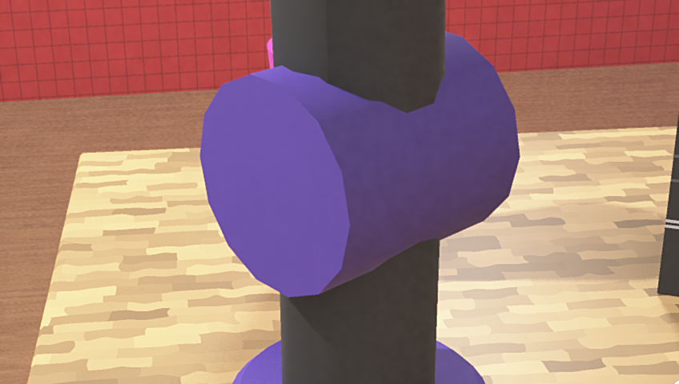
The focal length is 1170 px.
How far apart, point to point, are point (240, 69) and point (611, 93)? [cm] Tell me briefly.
Measured in 3D, the distance from point (240, 69) to point (611, 93) is 115.8cm.
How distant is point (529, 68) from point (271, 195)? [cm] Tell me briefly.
Taking depth into account, point (271, 195) and point (529, 68) are 355.5cm apart.
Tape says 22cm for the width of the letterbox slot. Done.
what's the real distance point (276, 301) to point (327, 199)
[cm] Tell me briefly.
Measured point to point, point (276, 301) and point (327, 199) are 21.3cm apart.
